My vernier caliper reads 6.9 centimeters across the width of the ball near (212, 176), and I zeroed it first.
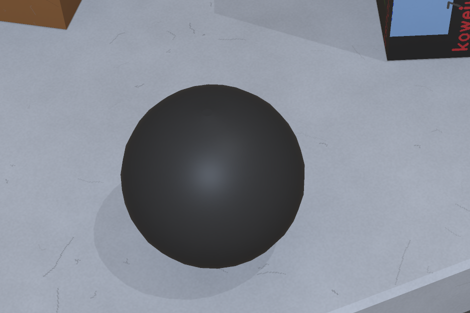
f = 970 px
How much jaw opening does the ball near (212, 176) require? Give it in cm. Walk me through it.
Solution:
True size = 6.9 cm (your figure)
So the width is 6.9 cm.
